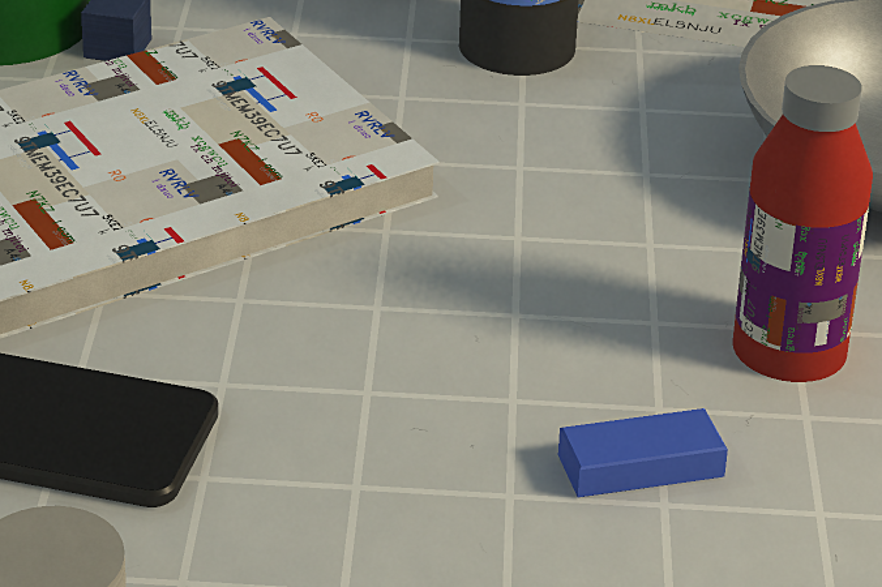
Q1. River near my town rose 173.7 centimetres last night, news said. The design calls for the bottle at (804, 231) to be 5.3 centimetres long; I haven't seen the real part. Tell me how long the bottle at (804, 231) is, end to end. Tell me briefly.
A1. close to 13.5 centimetres

